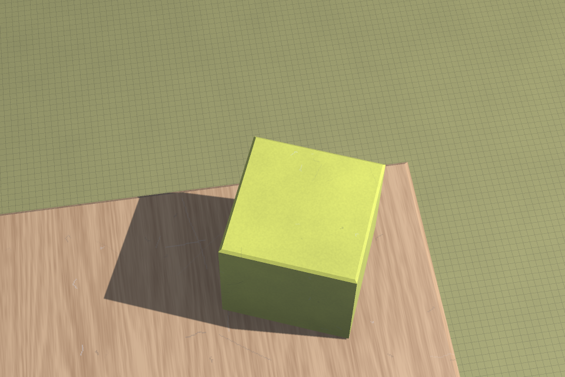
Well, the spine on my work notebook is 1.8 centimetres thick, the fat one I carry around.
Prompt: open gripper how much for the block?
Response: 5.4 centimetres

